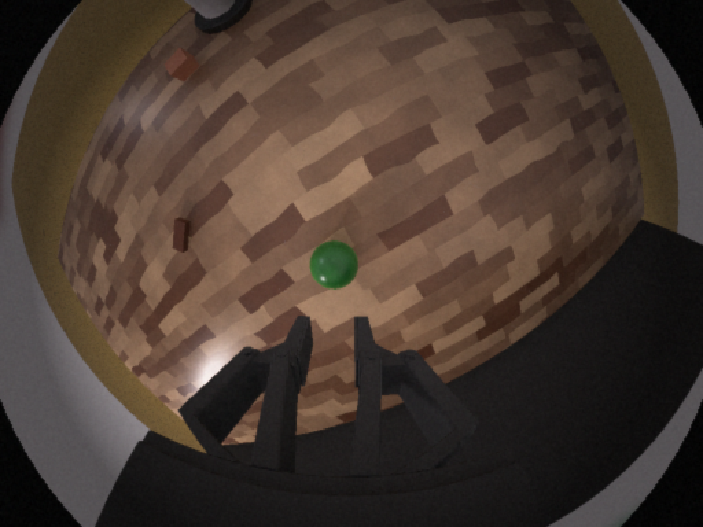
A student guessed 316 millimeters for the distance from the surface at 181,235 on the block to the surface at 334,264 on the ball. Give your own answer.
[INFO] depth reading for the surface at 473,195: 266 millimeters
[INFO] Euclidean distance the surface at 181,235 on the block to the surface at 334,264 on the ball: 229 millimeters
